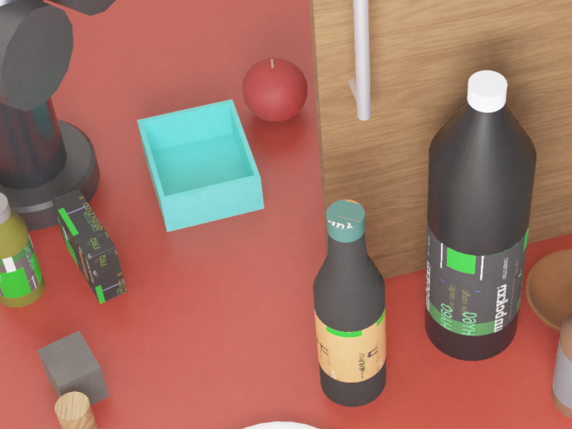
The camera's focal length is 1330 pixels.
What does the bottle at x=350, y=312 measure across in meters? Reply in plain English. Around 0.059 m, I'd say.
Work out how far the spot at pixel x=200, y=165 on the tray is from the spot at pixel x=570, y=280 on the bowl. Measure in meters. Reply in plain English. approx 0.402 m
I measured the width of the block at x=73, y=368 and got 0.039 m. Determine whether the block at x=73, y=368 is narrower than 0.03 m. Nope.
